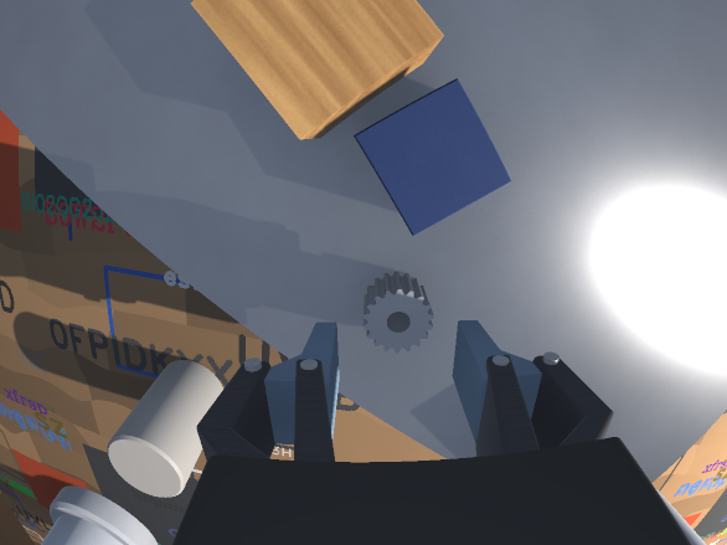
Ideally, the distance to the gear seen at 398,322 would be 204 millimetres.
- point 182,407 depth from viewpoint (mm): 140
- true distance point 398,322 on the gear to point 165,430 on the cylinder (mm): 95
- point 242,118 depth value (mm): 133
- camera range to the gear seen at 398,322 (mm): 147
